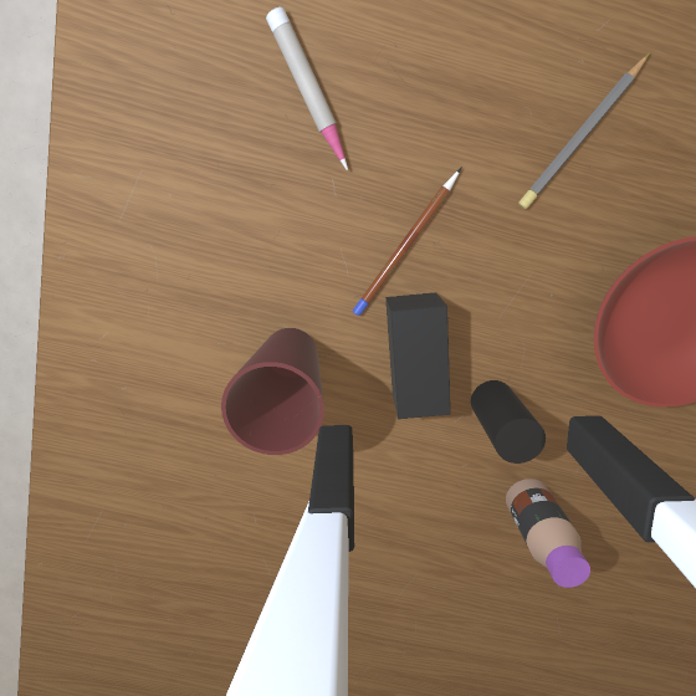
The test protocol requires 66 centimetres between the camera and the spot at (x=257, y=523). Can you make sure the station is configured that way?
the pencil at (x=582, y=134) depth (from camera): 36.1 centimetres
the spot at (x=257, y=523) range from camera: 48 centimetres
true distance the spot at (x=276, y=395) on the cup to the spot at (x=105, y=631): 36.3 centimetres
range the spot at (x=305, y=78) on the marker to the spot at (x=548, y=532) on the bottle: 40 centimetres
